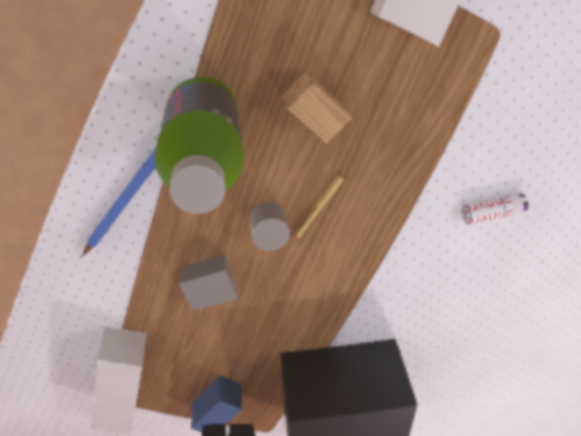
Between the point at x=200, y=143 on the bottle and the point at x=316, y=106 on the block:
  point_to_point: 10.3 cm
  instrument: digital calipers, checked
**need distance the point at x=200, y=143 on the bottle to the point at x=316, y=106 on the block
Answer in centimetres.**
10.3 cm

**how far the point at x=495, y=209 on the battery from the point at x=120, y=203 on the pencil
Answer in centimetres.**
Approximately 30.6 cm

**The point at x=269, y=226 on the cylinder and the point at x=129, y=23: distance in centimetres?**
Approximately 84.5 cm

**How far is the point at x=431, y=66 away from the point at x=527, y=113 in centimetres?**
Approximately 9.8 cm

